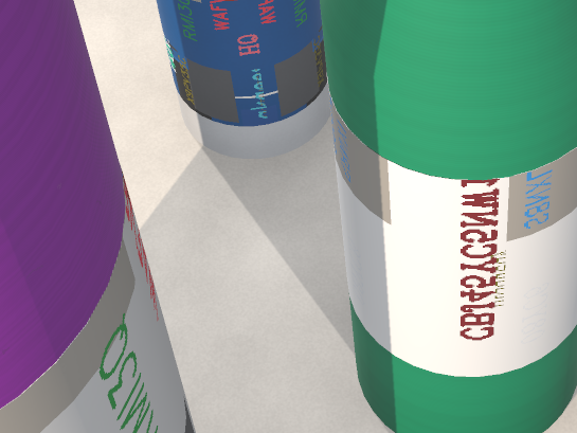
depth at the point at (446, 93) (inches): 11.2
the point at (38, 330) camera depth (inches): 9
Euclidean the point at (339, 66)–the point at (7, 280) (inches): 4.1
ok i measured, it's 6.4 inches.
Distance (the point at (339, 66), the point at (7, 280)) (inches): 6.4
